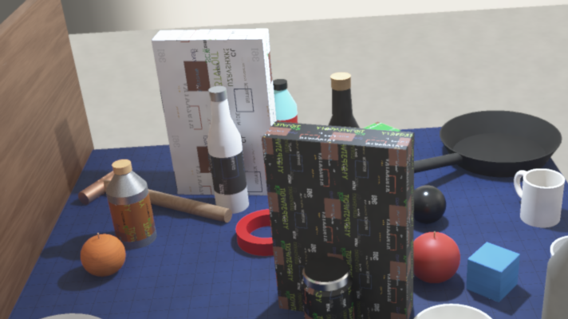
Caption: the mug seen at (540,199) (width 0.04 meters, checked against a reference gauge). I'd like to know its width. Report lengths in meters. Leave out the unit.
0.04
